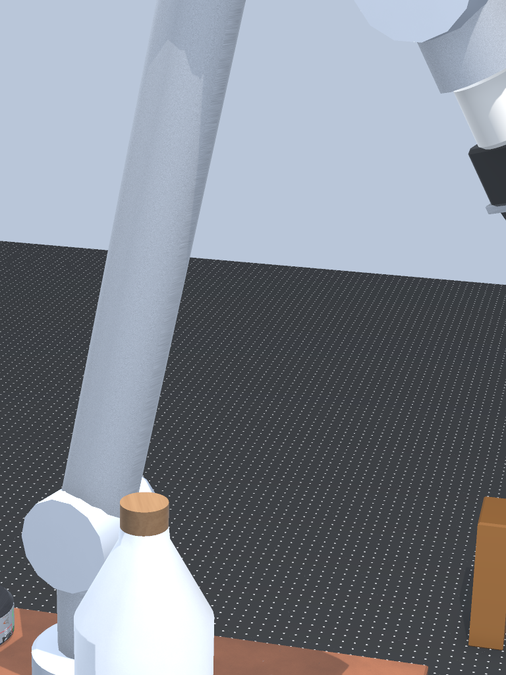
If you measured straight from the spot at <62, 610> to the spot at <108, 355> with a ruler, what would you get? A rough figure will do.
roughly 0.24 metres

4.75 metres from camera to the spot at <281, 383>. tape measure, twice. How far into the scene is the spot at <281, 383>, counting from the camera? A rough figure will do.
4.75 metres

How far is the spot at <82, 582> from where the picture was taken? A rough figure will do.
roughly 1.32 metres

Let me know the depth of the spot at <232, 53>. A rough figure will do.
roughly 1.17 metres

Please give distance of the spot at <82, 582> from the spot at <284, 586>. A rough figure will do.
roughly 2.21 metres

